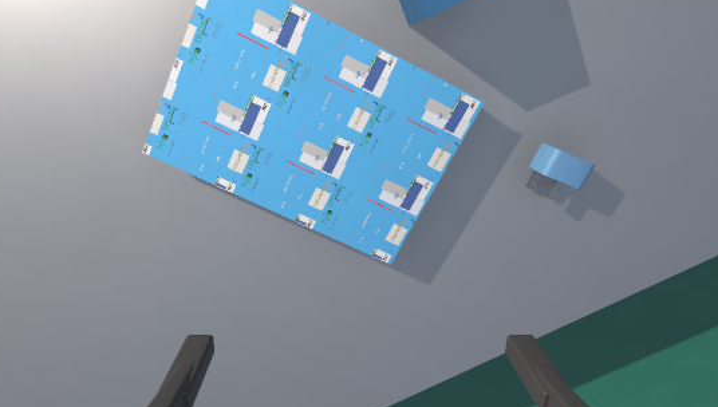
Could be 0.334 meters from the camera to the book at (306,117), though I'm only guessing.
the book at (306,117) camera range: 0.372 meters.
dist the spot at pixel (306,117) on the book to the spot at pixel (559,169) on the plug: 0.226 meters.
